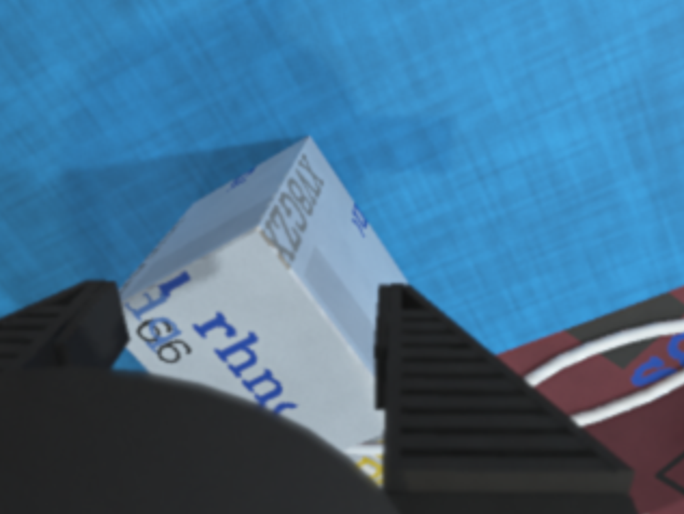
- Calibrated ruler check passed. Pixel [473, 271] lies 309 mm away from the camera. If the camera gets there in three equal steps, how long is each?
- 103 mm
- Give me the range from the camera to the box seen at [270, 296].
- About 207 mm
